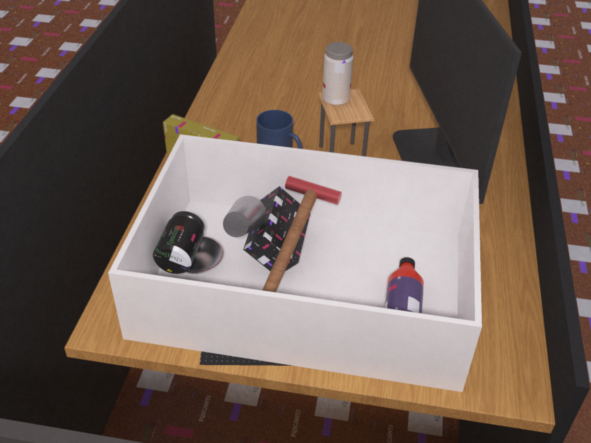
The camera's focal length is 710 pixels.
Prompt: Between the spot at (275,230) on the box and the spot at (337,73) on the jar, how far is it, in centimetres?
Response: 39.9 centimetres

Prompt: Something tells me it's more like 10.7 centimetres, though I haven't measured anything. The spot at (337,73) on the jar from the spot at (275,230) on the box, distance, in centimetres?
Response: 39.9 centimetres

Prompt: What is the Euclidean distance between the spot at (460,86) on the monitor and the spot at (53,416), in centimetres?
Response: 127.1 centimetres

